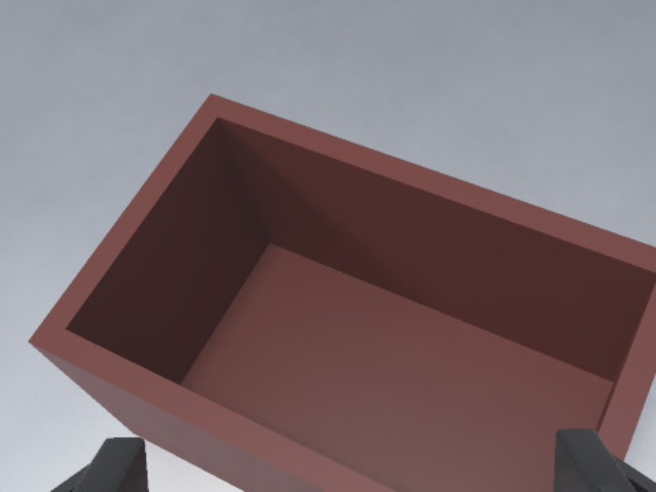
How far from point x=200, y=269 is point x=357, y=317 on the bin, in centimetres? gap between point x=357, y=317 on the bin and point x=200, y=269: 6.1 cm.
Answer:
6.1 cm
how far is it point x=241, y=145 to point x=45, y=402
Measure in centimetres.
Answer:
roughly 12.6 cm
